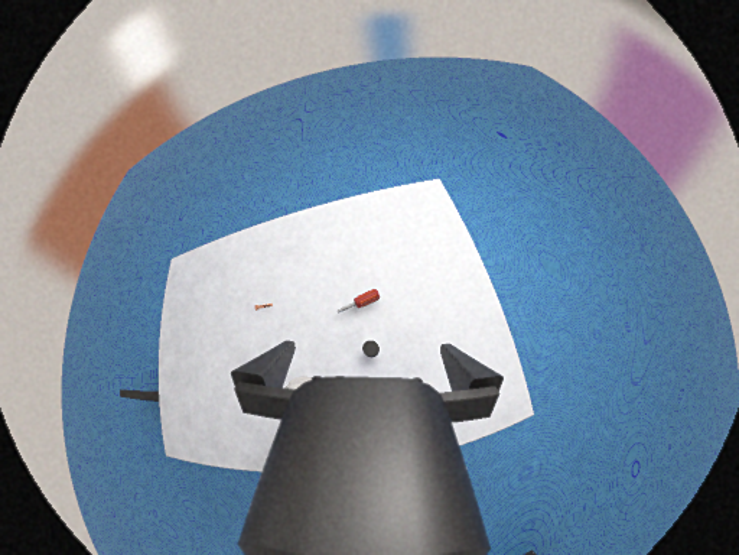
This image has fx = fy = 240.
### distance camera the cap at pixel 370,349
44.1 cm

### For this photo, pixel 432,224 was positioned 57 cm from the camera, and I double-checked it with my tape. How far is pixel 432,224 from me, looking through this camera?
57 cm

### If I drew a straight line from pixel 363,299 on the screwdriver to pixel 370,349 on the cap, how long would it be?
9.9 cm

